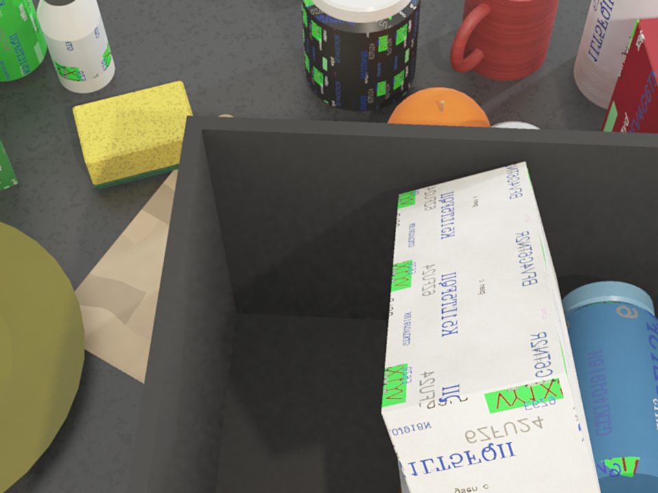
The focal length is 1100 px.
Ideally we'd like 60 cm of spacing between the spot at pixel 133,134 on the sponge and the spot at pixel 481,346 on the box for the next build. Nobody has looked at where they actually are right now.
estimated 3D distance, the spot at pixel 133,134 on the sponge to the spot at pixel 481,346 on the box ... 45.3 cm.
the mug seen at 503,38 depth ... 85.3 cm.
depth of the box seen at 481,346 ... 44.2 cm.
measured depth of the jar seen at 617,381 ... 60.9 cm.
